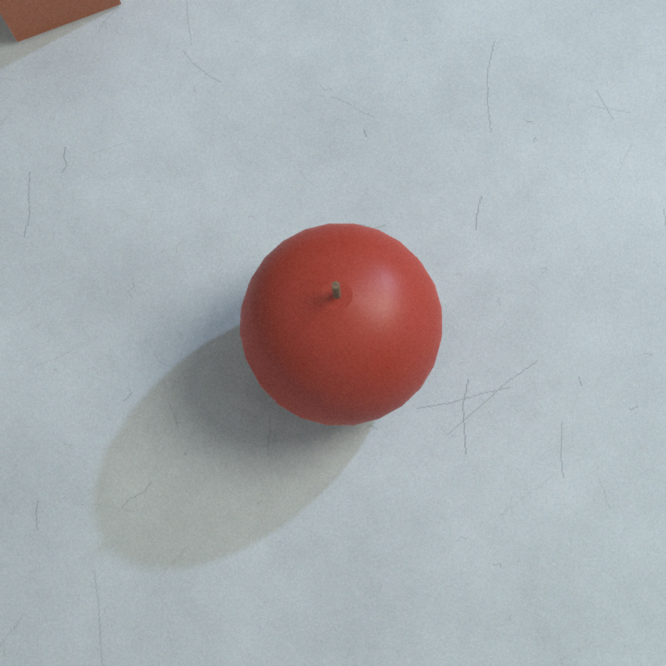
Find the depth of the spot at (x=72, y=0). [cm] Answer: 43.3 cm
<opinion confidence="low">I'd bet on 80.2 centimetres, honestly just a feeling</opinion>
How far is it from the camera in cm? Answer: 43.3 cm
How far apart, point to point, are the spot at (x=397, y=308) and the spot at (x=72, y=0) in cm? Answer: 20.3 cm
